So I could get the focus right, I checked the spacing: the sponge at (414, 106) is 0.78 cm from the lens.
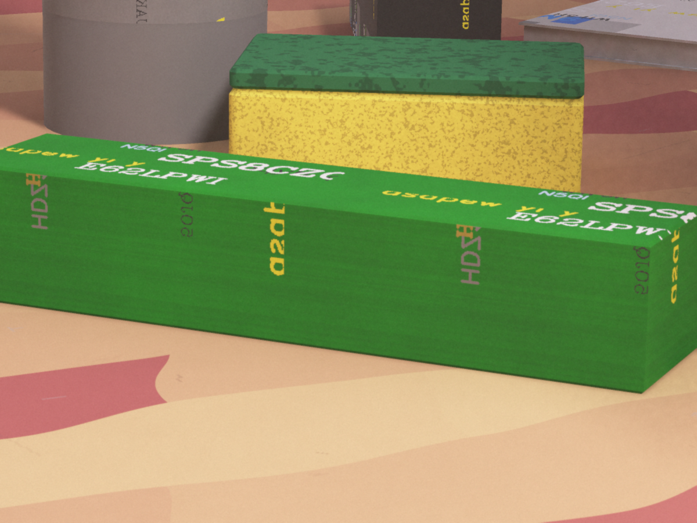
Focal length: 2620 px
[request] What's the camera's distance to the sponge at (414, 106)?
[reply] 0.78 cm can't be right. It looks like about 0.783 m.
